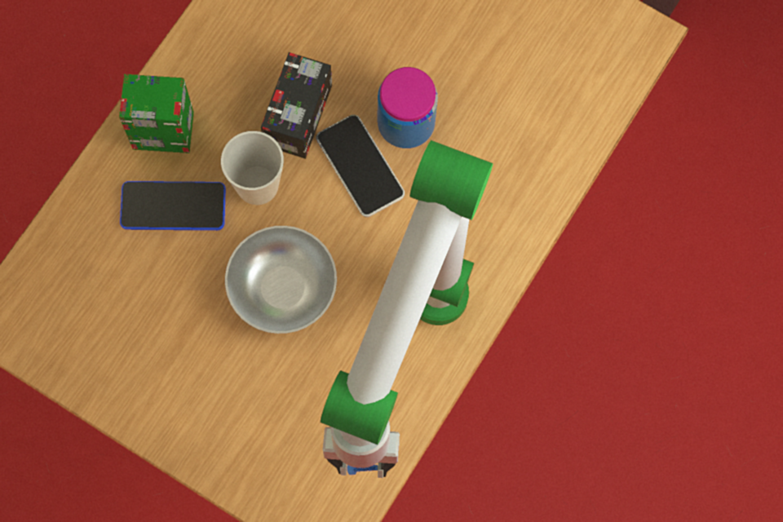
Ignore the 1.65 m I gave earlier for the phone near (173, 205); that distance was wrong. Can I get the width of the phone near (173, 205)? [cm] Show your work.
Distance from the camera ≈ 232.0 cm
Opposite edges: (172, 229), (173, 181)
Apparent size = sqrt((173 - 172)^2 + (229 - 181)^2) = 48 px
Focal length ≈ 1590 px
Real size = distance from the camera * apparent size / focal length = 232.0 * 48 / 1590 = 7.0 cm
